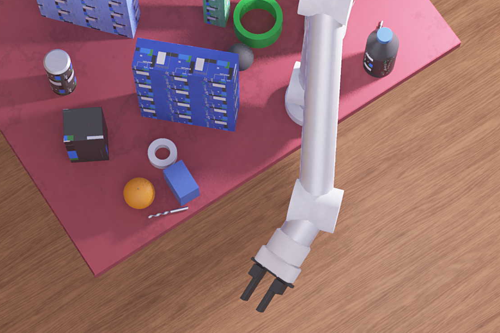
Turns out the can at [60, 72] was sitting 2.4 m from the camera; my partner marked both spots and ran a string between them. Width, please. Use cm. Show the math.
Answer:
Depth ≈ 240.0 cm (as stated)
Opposite edges: (47, 76), (72, 68)
Size in the image = sqrt((72 - 47)^2 + (76 - 68)^2) = 26 px
Focal length ≈ 1630 px
Physical size = depth * size in the image / focal length = 240.0 * 26 / 1630 = 3.8 cm
